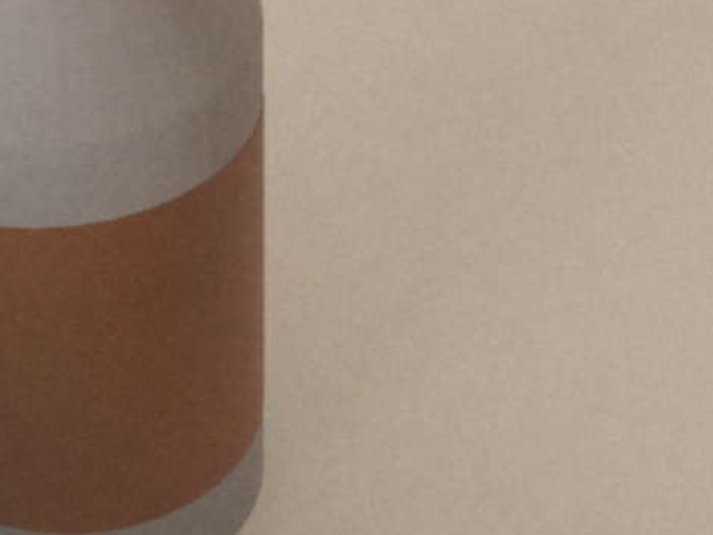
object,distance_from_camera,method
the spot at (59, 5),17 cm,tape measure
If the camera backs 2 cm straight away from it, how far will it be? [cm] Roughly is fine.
19
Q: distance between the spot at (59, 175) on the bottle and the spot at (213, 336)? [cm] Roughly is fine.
3
